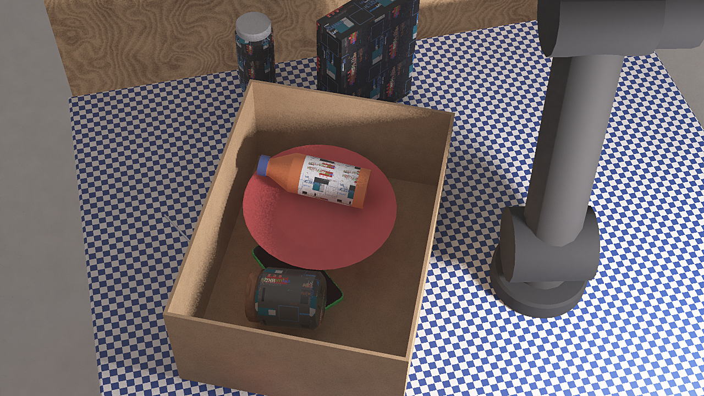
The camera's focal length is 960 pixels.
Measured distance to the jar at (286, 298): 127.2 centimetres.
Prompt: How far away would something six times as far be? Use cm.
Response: 763.2

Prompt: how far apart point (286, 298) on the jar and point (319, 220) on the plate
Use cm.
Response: 14.1

